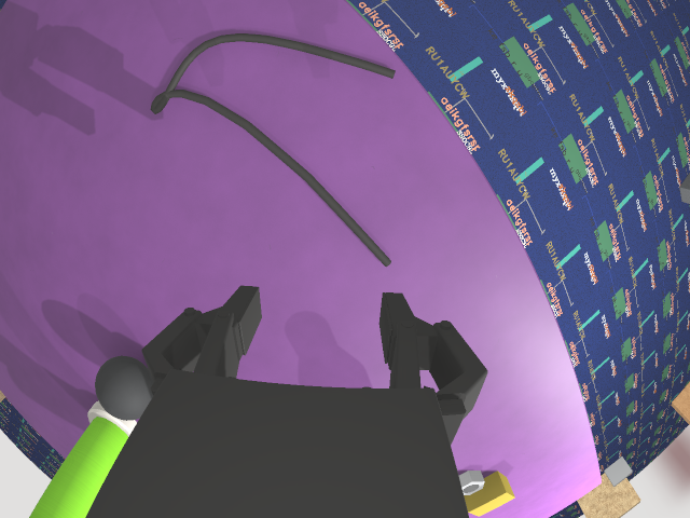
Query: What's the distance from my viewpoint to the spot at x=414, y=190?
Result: Roughly 0.218 metres
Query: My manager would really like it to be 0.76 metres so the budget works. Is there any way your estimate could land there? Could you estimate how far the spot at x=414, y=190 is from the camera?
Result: Roughly 0.218 metres
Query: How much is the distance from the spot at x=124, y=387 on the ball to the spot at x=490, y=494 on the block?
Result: Roughly 0.472 metres
